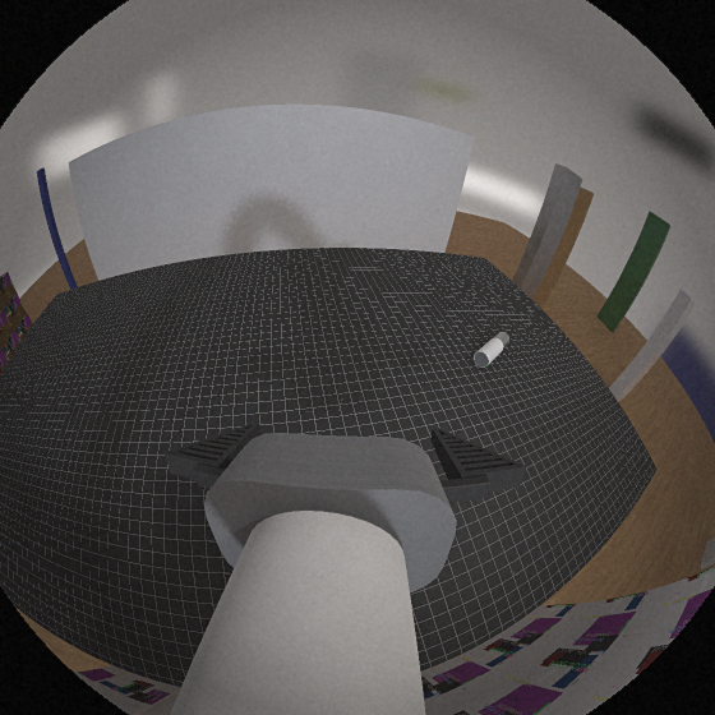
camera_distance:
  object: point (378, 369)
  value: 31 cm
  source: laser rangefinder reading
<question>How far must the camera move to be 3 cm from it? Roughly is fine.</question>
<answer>That would be 28 cm.</answer>
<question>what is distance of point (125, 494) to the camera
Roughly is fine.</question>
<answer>The depth is 16 cm.</answer>
